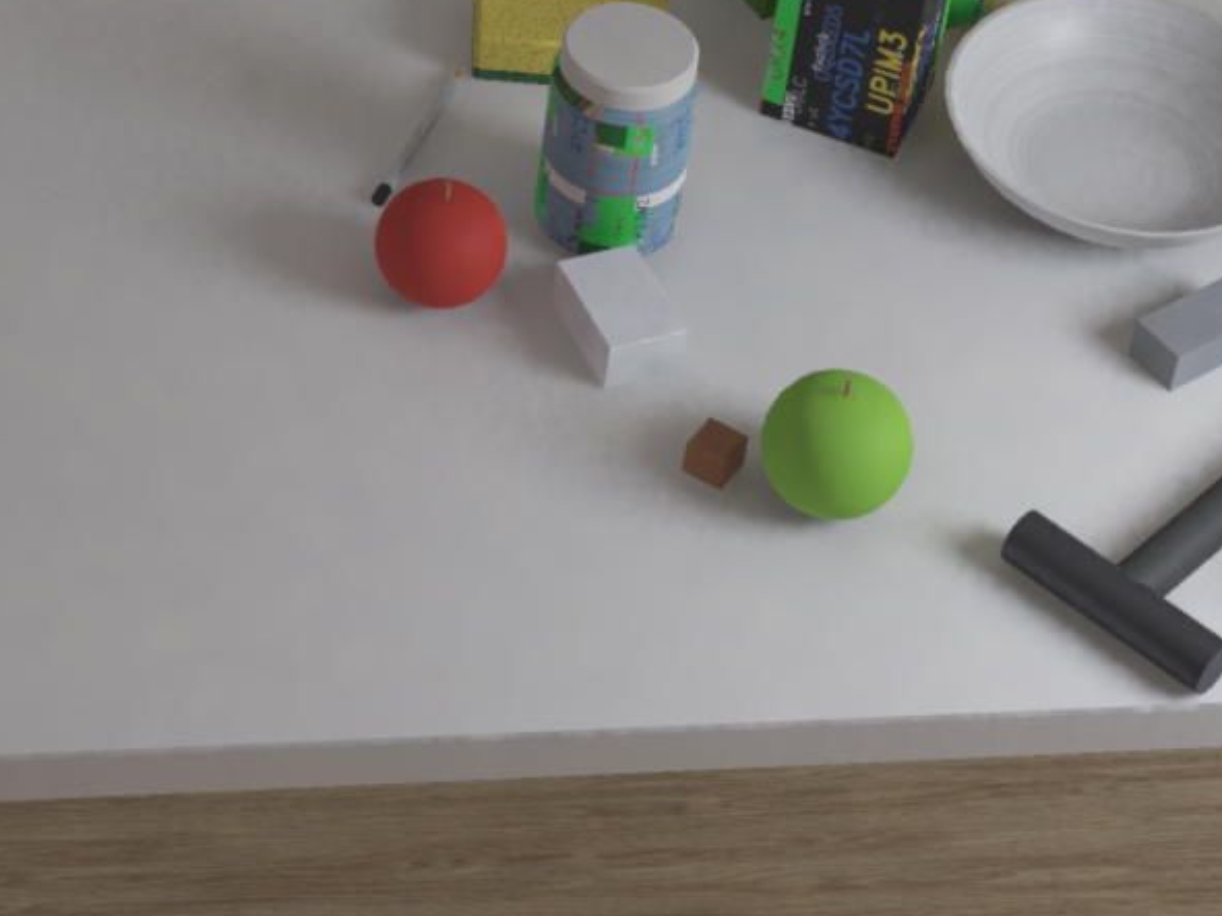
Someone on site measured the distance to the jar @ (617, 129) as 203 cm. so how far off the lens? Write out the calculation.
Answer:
Depth ≈ 203.0 cm (as stated)
There's nothing to calculate: the depth is 203.0 cm.
